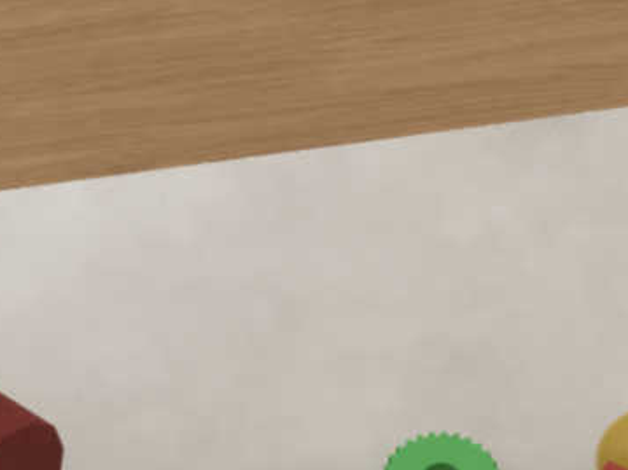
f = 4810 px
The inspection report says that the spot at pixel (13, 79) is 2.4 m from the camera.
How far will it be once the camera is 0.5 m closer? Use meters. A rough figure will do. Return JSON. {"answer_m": 1.9}
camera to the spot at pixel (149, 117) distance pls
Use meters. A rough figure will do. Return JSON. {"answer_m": 2.4}
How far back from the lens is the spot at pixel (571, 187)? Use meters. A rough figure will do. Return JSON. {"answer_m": 1.5}
